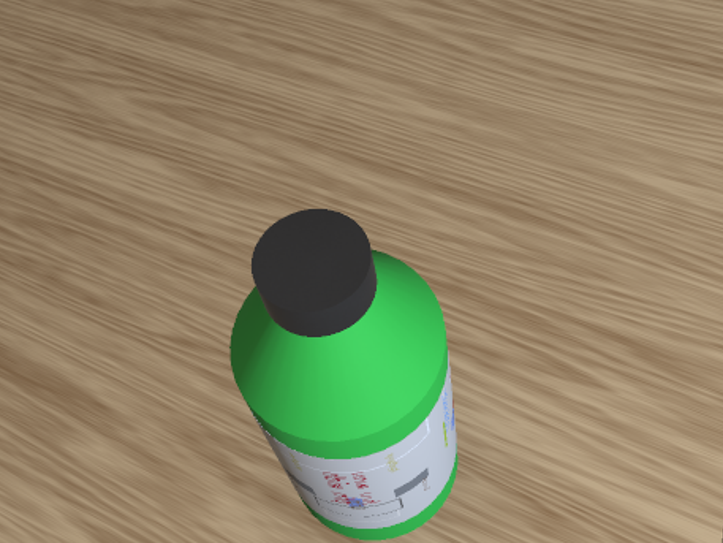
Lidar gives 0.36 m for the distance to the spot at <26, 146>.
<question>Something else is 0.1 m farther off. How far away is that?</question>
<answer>0.46 m</answer>
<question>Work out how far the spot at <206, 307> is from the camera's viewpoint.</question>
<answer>0.31 m</answer>
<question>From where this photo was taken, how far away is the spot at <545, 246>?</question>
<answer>0.31 m</answer>
